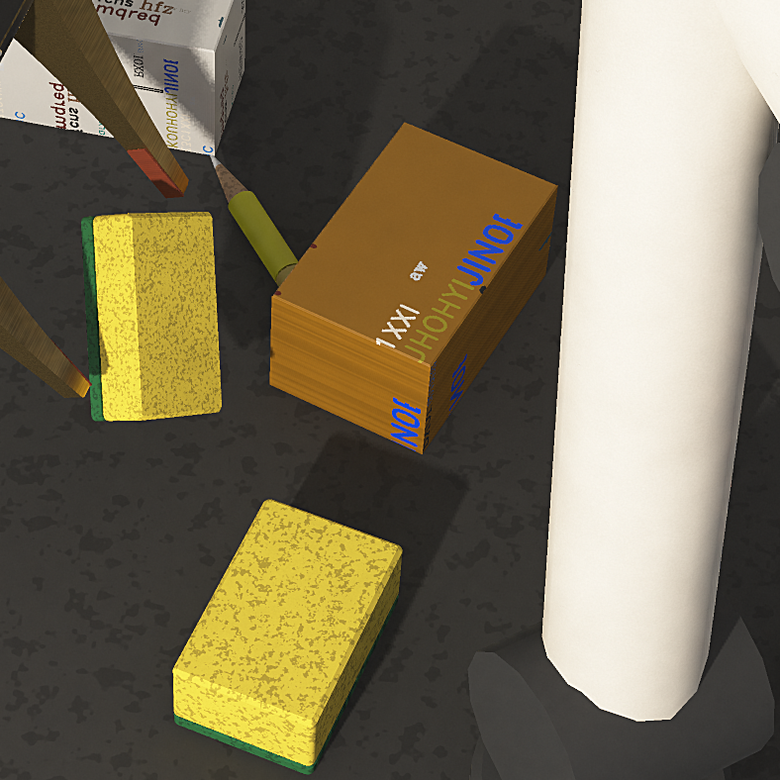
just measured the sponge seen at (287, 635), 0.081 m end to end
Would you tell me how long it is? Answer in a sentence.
The stated value is 0.081 m.
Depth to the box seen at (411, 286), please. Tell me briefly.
0.961 m.
